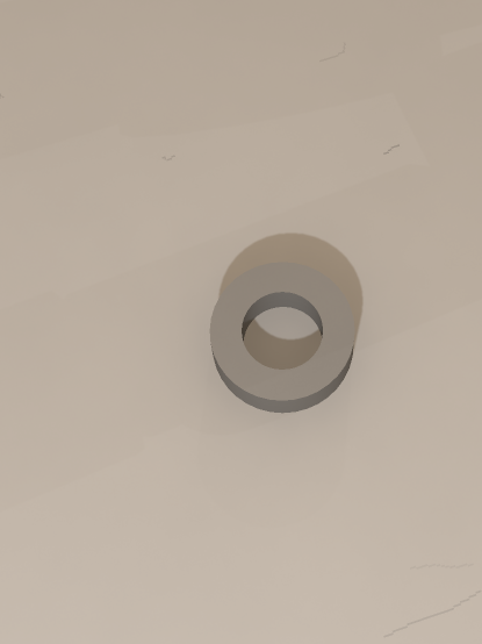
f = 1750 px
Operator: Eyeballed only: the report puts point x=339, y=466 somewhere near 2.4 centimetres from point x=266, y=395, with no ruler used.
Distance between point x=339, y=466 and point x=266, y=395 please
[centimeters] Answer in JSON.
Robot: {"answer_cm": 4.2}
